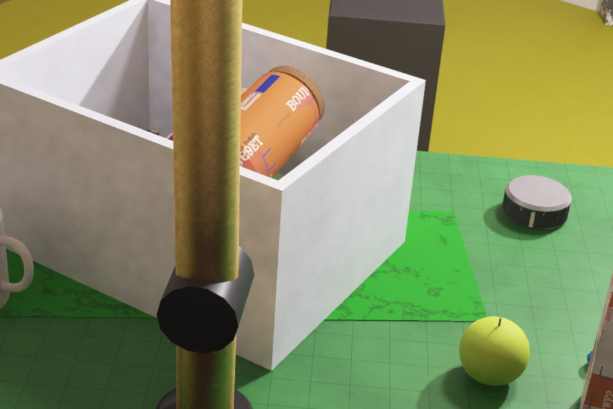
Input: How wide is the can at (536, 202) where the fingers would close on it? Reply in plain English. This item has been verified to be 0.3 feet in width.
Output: Using the given value, 0.3 feet.
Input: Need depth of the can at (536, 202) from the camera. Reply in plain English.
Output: 5.2 feet.
